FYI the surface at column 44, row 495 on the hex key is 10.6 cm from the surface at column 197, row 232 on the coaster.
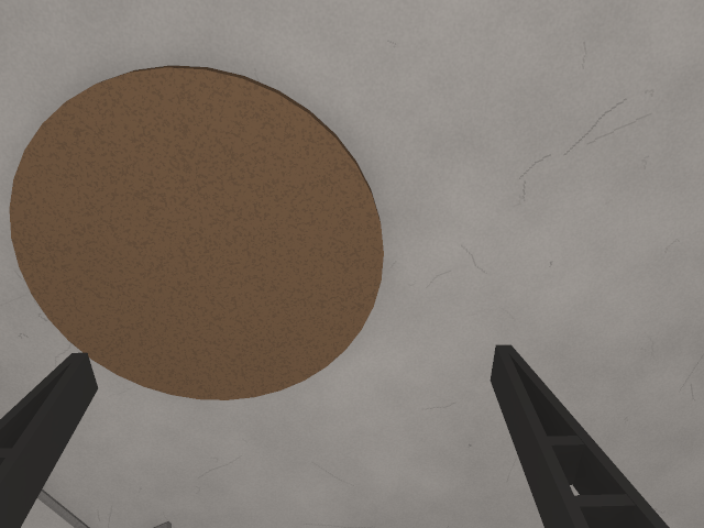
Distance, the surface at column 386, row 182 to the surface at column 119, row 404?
9.7 cm
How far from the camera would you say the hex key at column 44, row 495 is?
16.3 cm
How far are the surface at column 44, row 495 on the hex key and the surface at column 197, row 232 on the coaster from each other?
10.6 cm
